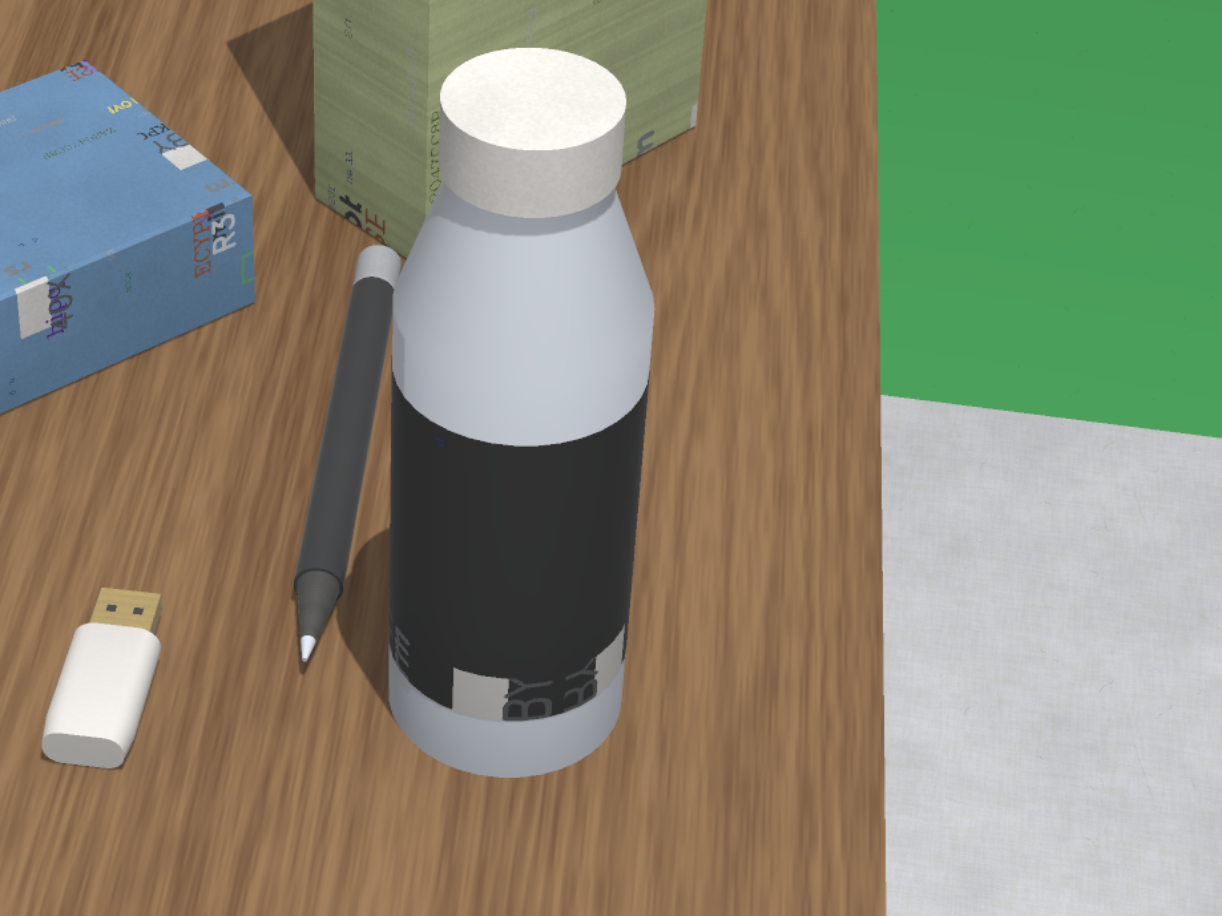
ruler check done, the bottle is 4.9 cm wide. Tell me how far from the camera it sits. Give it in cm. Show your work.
True size ≈ 4.9 cm, as given
Edges: (392, 410), (646, 415)
Size in the image = √((646 - 392)² + (415 - 410)²) = 254 px
Focal length ≈ 2900 px
Depth = focal length · true size / size in the image = 2900 · 4.9 / 254 = 55.9 cm
